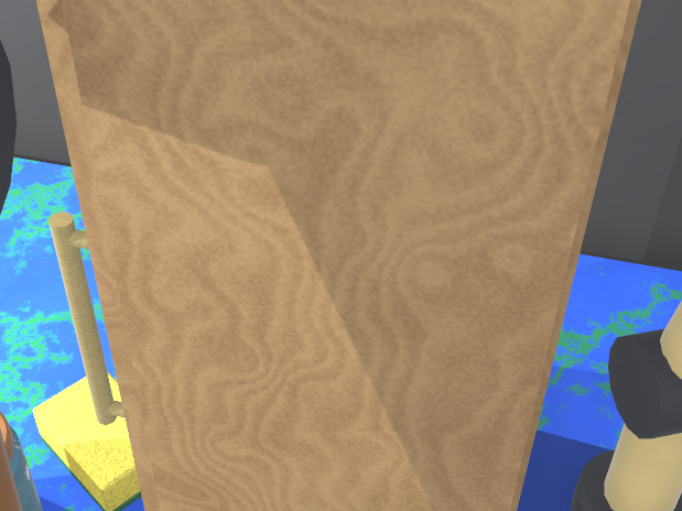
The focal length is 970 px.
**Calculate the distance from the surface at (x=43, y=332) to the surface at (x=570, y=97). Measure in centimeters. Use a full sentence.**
A straight line from the surface at (x=43, y=332) to the surface at (x=570, y=97) would be 62.8 cm long.

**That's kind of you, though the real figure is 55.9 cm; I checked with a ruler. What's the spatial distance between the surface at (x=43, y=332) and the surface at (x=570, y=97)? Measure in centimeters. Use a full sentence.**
The Euclidean distance from the surface at (x=43, y=332) to the surface at (x=570, y=97) measures 55.9 cm.

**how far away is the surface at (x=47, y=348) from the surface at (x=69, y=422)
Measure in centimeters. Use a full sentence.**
The Euclidean distance from the surface at (x=69, y=422) to the surface at (x=47, y=348) measures 10.6 cm.

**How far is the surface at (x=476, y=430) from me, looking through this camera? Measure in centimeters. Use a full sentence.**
The z-distance from the camera to the surface at (x=476, y=430) is 36.1 cm.

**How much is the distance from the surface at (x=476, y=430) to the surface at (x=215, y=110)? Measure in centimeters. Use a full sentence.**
The straight-line distance between the surface at (x=476, y=430) and the surface at (x=215, y=110) is 15.5 cm.

